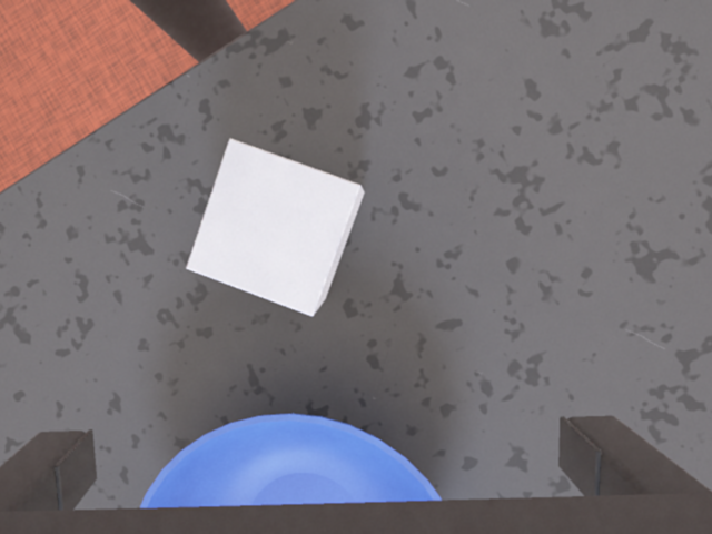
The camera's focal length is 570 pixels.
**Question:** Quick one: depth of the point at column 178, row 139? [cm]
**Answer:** 29.4

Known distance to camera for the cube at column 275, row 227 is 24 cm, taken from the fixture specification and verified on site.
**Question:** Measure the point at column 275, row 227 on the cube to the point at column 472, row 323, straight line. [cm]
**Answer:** 12

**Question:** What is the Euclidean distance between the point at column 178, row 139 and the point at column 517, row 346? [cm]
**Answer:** 20.7

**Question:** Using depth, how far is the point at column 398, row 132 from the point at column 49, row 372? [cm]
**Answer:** 23.3

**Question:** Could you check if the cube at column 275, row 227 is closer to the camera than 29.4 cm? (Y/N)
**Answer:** Y

